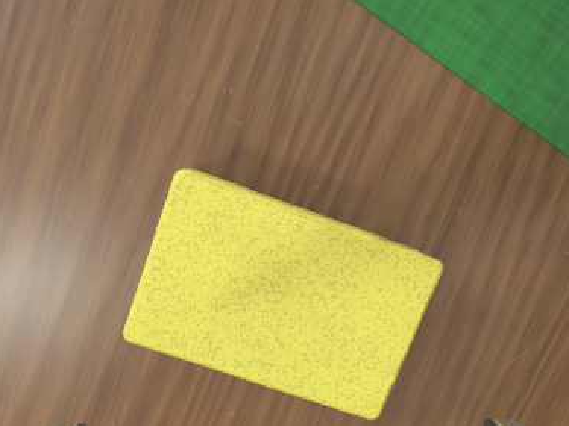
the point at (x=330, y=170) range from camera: 20cm
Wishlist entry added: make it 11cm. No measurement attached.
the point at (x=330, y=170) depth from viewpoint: 20cm
